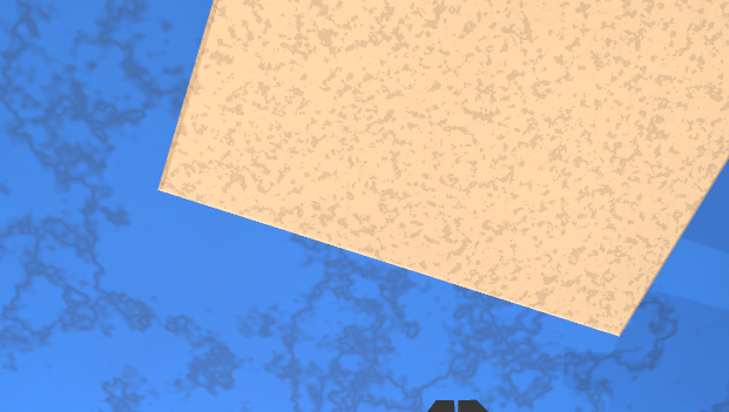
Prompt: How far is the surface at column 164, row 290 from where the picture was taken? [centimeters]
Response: Somewhere near 25 centimeters.

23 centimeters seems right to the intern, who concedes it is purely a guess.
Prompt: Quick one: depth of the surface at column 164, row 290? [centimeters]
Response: Estimated at 25 centimeters.

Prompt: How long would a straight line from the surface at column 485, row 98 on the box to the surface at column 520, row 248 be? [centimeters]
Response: About 3 centimeters, straight-line.

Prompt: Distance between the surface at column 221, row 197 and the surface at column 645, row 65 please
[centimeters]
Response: Around 7 centimeters, point to point.

